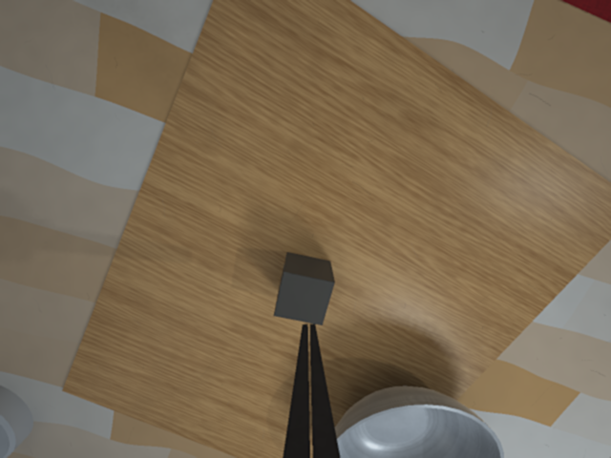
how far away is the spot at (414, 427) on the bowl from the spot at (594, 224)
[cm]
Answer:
24.8 centimeters
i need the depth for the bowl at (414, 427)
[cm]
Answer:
28.6 centimeters
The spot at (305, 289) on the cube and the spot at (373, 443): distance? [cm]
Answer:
21.6 centimeters
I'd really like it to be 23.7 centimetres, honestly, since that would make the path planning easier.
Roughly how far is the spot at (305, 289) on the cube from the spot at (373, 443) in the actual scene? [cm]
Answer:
21.6 centimeters
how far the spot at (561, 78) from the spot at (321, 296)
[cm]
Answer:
22.7 centimeters
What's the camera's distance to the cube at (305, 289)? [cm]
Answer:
19.9 centimeters
